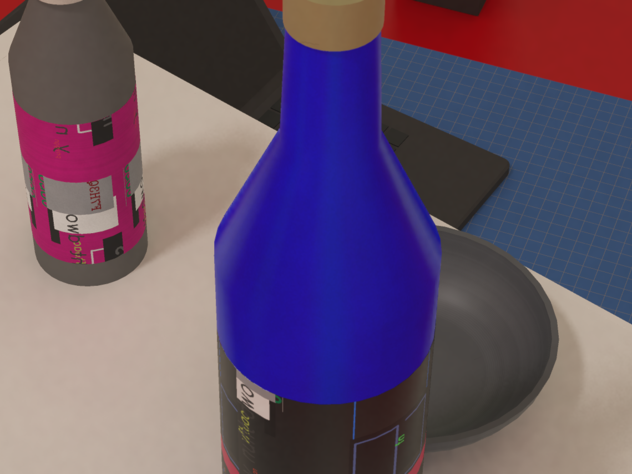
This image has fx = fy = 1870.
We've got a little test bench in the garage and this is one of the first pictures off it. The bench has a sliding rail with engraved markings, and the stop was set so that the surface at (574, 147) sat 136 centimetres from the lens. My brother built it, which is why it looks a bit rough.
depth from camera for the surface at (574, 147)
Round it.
136 centimetres

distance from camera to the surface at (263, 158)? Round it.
53 centimetres

